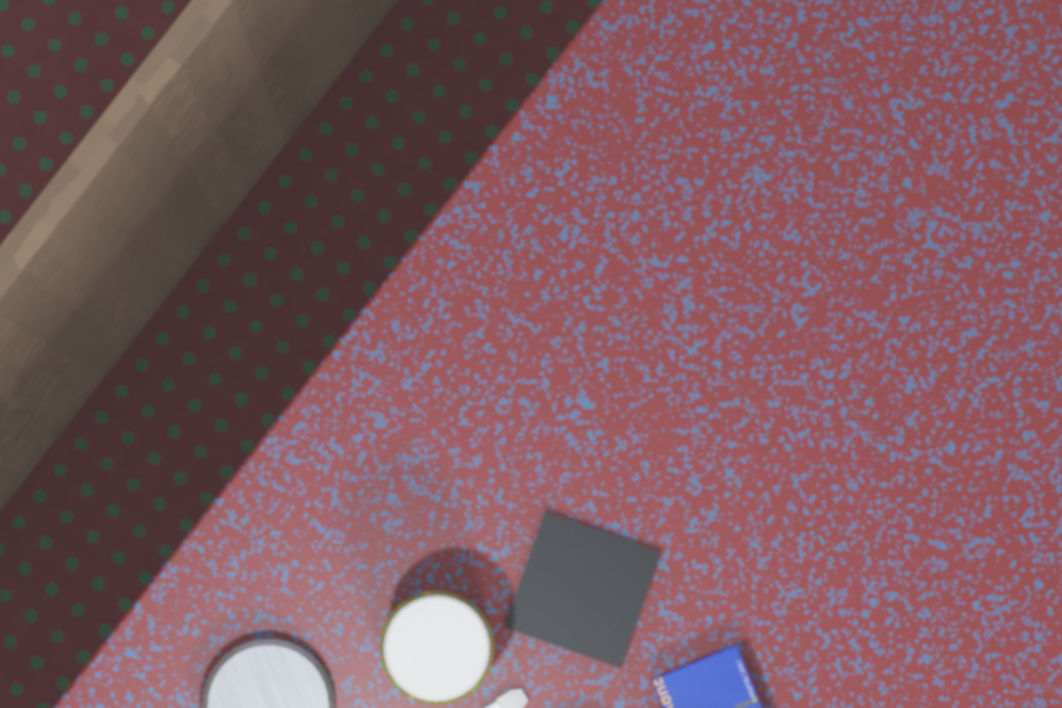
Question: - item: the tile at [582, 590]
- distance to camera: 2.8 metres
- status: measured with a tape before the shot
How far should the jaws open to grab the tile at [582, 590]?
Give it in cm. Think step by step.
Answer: Depth = 280.0 cm (from the question)
Endpoints: (526, 570), (640, 610)
Apparent size = sqrt((640 - 526)**2 + (610 - 570)**2) = 121 px
Focal length ~ 4360 px
Real size = depth * apparent size / focal length = 280.0 * 121 / 4360 = 7.8 cm
